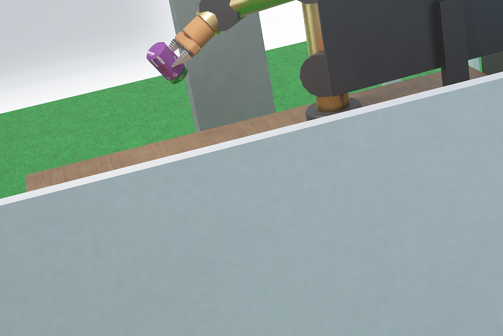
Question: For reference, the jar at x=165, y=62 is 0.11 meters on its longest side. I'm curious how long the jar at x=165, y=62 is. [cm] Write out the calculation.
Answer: True size = 11.0 cm (given)
Answer: 11.0 cm
